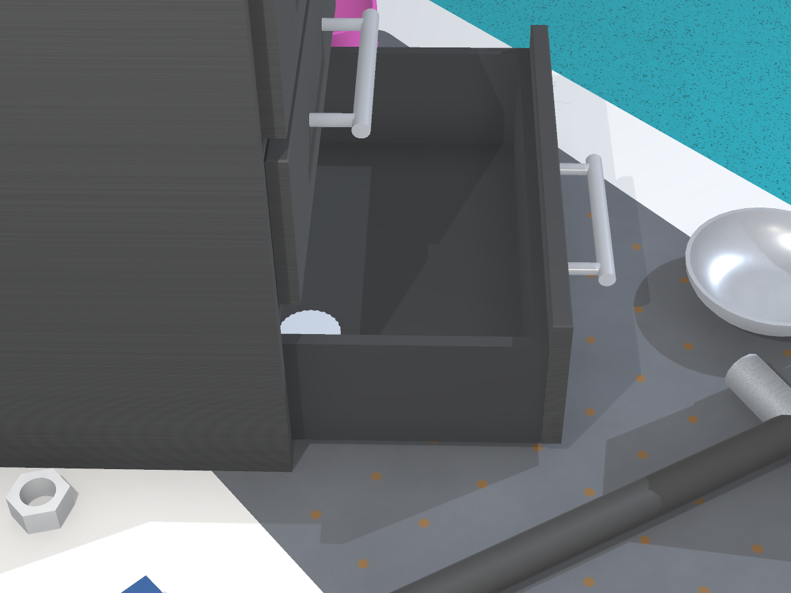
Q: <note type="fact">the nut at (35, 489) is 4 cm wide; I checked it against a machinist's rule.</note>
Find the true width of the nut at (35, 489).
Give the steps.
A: Real size = 4.0 cm, as given
There's nothing to calculate: the width is 4.0 cm.
